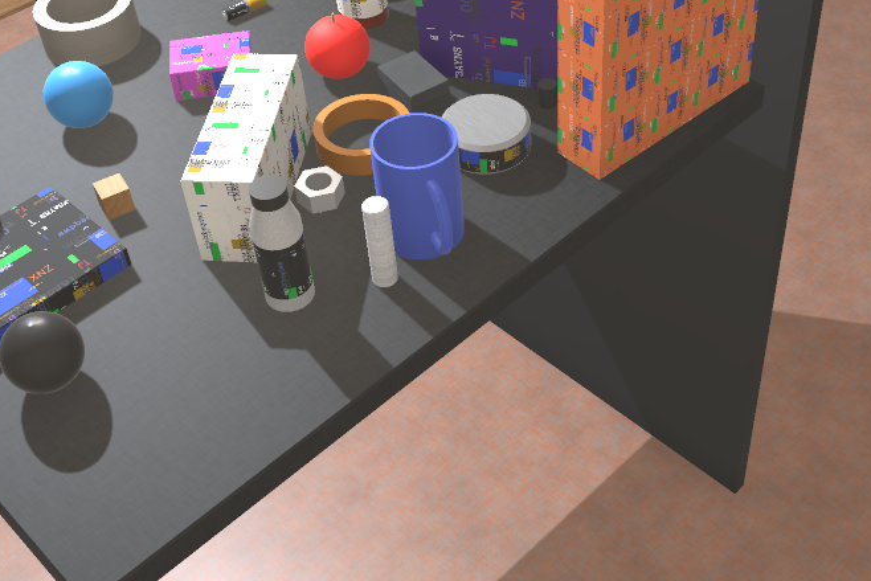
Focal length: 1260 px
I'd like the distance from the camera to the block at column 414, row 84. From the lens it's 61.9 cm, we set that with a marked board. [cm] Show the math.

Distance = 61.9 cm (as stated)
So the depth is 61.9 cm.
